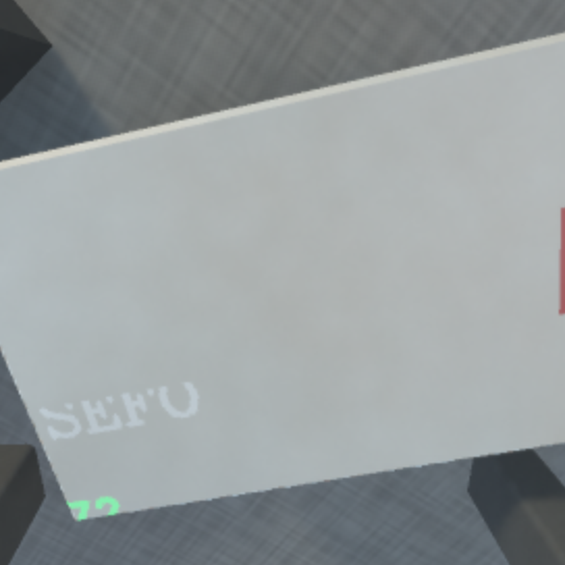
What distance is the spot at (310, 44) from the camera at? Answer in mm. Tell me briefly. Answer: 142 millimetres from the camera.
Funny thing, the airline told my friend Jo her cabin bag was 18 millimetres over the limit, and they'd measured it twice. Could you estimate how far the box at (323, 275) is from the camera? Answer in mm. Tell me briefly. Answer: It's roughly 67 millimetres from the lens.
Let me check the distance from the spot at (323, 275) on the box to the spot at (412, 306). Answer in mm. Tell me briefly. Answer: I get 12 millimetres.
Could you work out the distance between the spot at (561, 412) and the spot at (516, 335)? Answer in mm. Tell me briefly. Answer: That's roughly 15 millimetres.
